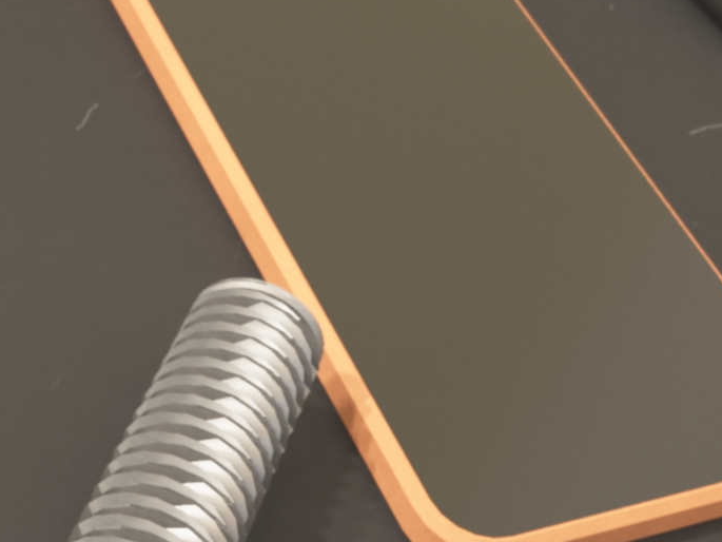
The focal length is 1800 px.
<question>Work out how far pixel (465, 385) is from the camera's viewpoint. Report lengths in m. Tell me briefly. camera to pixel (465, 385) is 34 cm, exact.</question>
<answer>Depth: 0.34 metres.</answer>
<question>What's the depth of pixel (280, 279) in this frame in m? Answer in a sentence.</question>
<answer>The camera is 0.351 metres from pixel (280, 279).</answer>
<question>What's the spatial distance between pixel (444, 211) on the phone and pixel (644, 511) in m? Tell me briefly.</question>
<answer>0.078 metres</answer>
